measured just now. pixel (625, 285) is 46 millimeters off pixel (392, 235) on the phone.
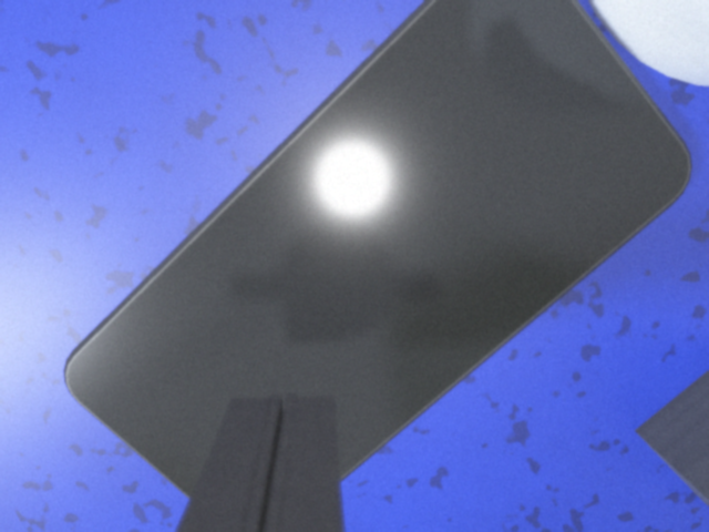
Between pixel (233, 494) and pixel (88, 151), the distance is 67 millimeters.
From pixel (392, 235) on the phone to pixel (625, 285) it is 46 millimeters.
